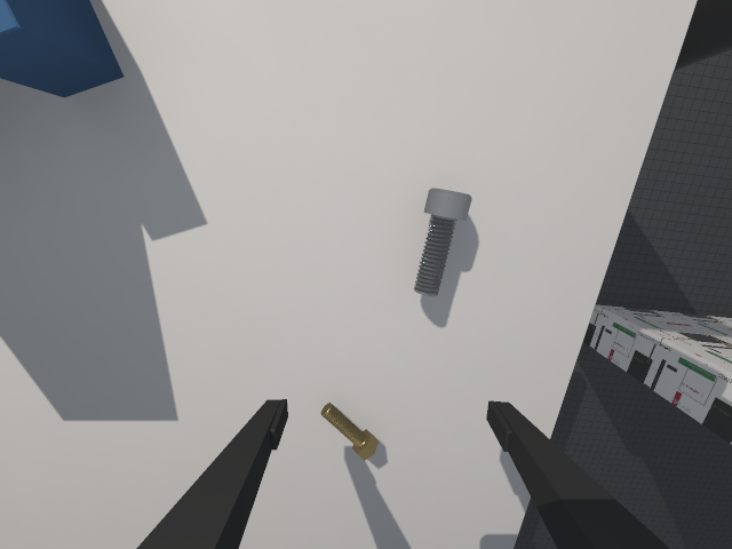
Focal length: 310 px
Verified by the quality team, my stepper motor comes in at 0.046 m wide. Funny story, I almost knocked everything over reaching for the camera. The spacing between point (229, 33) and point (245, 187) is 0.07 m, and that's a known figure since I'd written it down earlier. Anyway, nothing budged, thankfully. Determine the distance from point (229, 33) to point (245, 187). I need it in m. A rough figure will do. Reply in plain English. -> The segment joining point (229, 33) and point (245, 187) has a length of 0.07 m.
